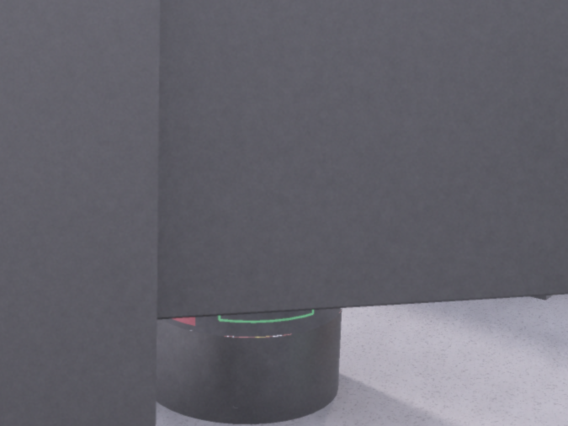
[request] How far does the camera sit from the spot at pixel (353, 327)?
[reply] Approximately 76.2 cm
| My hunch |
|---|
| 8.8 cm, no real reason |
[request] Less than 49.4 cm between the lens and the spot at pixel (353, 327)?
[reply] No
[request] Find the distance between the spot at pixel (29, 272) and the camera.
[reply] Approximately 44.6 cm
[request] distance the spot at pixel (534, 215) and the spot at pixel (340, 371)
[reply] Approximately 21.5 cm
